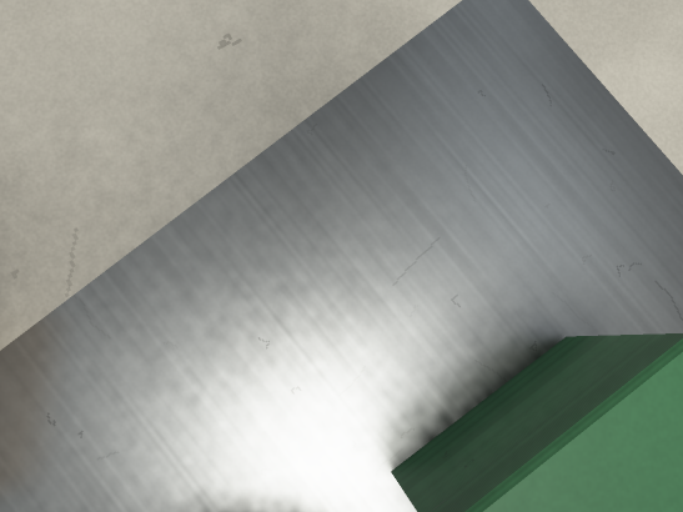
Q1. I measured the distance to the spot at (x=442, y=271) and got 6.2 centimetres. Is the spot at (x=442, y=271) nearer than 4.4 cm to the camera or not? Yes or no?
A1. No.

